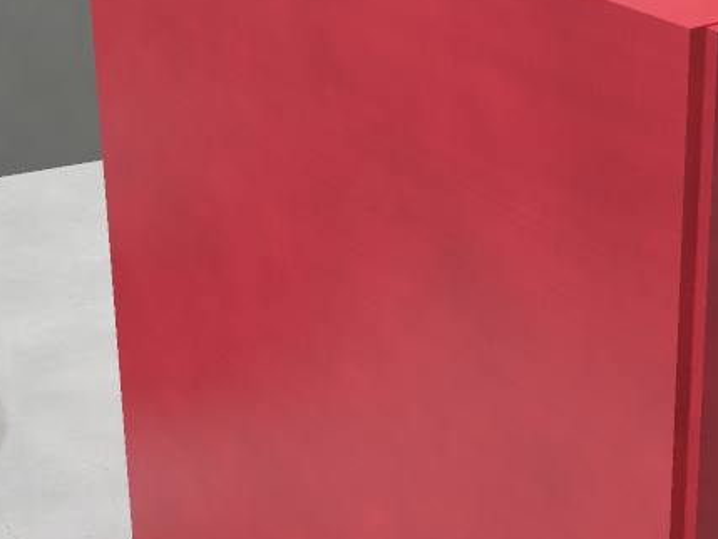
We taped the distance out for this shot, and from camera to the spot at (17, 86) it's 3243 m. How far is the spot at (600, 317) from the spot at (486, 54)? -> ~62 mm
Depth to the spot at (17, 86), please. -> That 3243 m doesn't fit this picture. I'd estimate 3243 mm.
